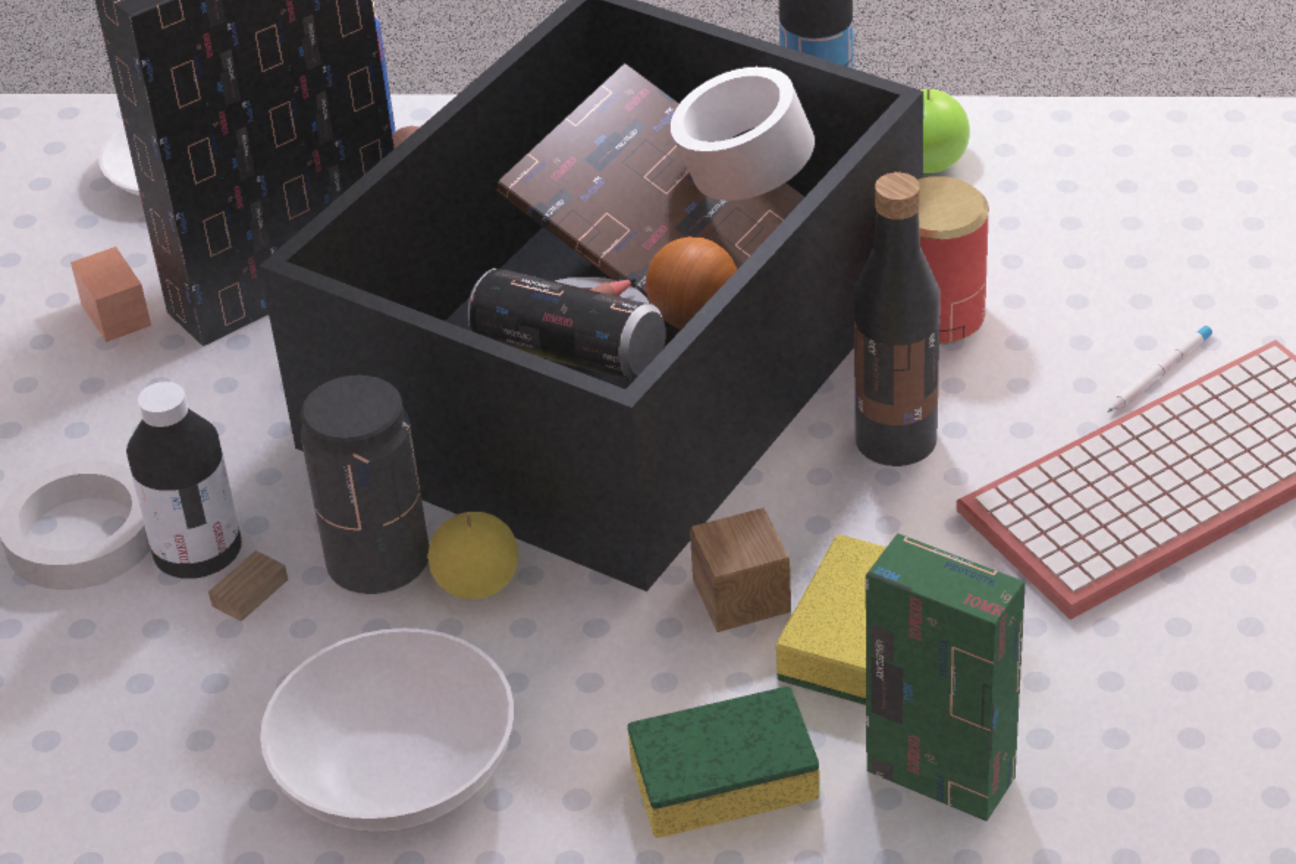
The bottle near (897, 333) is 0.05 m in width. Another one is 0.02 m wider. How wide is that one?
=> 0.07 m
